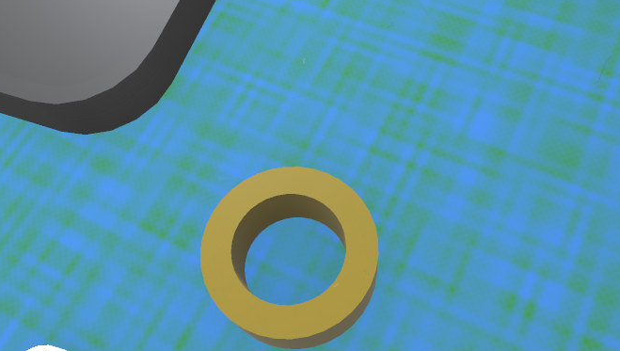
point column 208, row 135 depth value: 189 millimetres
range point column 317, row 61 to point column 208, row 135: 48 millimetres
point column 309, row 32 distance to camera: 205 millimetres
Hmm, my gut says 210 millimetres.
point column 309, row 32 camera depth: 205 millimetres
